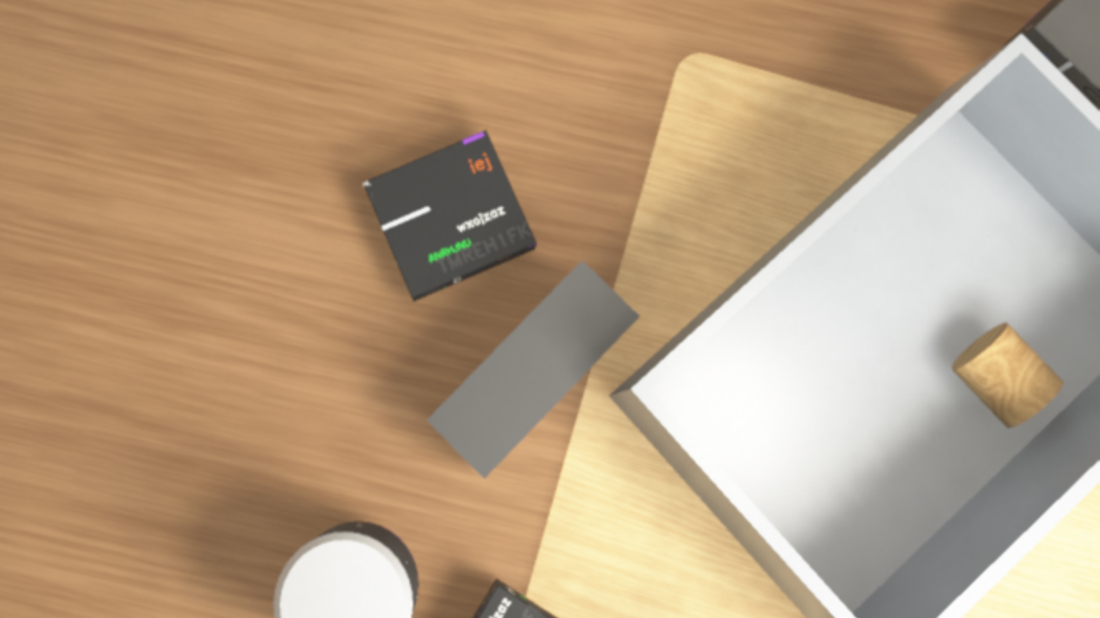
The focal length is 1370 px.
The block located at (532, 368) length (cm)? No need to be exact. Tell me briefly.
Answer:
Probably 13 centimeters.
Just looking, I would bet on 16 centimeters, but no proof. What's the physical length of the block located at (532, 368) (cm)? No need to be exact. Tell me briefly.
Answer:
13 centimeters end to end.
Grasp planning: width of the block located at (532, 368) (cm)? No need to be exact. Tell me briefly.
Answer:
roughly 5 centimeters
